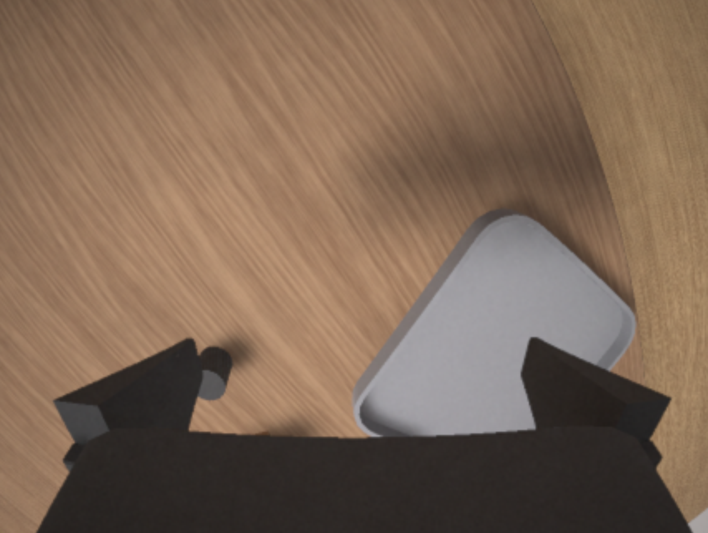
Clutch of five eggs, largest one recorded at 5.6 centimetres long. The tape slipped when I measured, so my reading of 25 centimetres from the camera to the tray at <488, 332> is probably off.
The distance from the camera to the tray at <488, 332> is 21.5 centimetres.
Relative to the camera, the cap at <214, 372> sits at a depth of 18.7 centimetres.
